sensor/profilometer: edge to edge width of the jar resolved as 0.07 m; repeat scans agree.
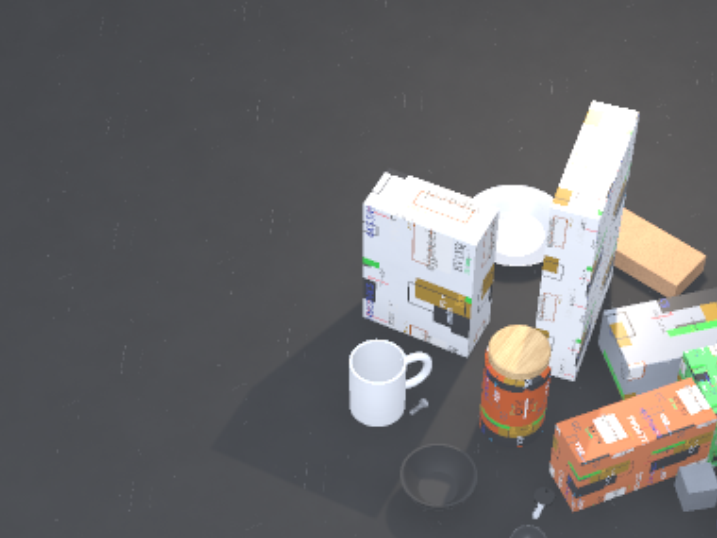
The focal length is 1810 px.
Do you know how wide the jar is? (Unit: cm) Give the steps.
Physical size: about 7.0 cm (your figure)
No estimate is needed, so the answer is 7.0 cm.
